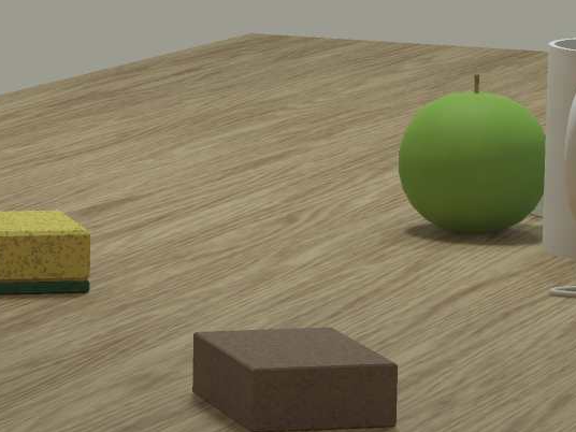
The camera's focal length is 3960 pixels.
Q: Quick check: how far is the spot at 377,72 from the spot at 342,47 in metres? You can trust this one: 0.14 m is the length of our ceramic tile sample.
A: Close to 0.17 m.
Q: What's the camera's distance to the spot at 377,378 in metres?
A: Approximately 1.63 m.
